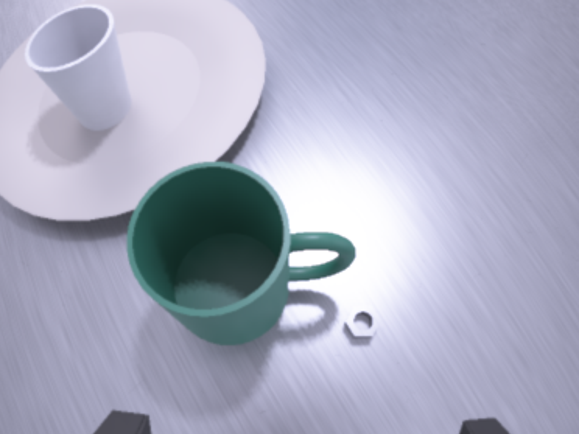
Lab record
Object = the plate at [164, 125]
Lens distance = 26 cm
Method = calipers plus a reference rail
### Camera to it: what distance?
Using the given value, 26 cm.

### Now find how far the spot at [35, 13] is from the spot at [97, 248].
Straight line: 24.7 cm.

